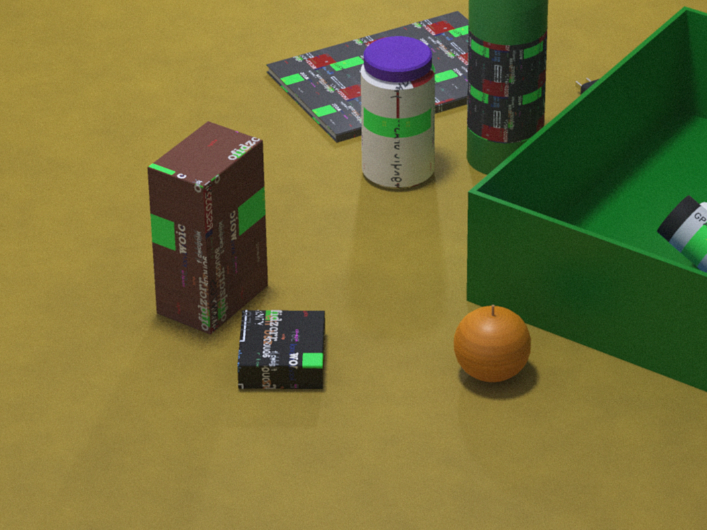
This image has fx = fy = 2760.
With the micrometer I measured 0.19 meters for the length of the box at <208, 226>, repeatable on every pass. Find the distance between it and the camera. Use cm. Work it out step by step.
Real size: about 19.0 cm (given)
Endpoints: (204, 124), (211, 333)
Size in the image = sqrt((211 - 204)^2 + (333 - 124)^2) = 209 px
Distance = focal length * real size / size in the image = 2760 * 19.0 / 209 = 250.9 cm
